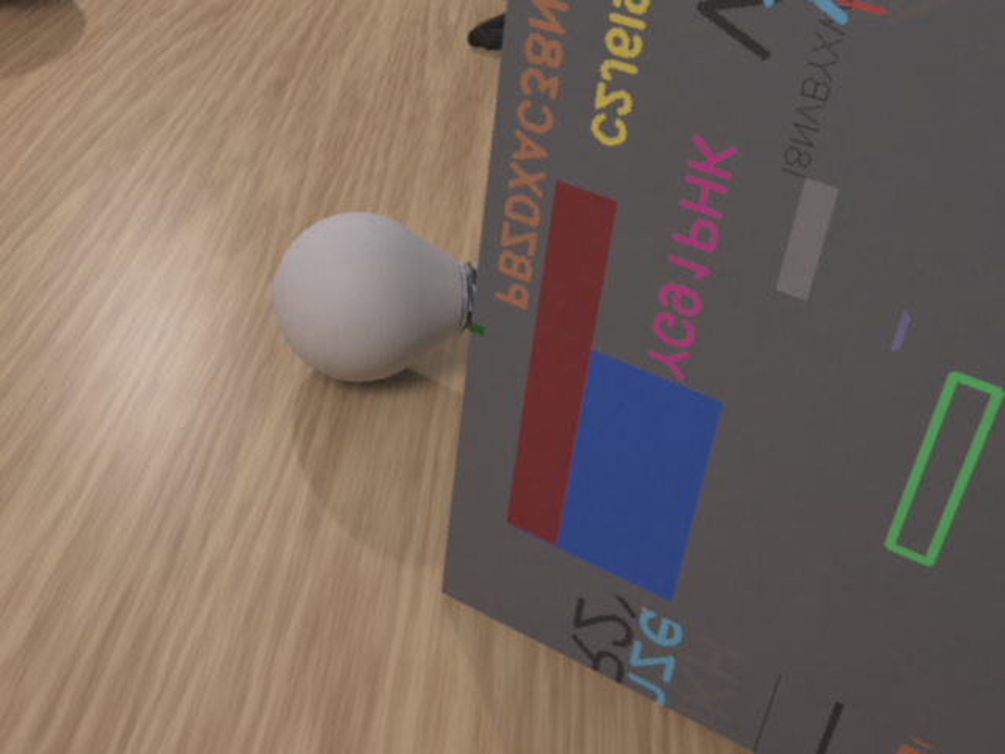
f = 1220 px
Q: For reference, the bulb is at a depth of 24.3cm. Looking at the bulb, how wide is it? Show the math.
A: Depth = 24.3 cm (from the question)
Opposite edges: (283, 257), (443, 340)
Apparent size = √((443 − 283)² + (340 − 257)²) = 180 px
True size = depth × apparent size / focal length = 24.3 × 180 / 1220 = 3.6 cm
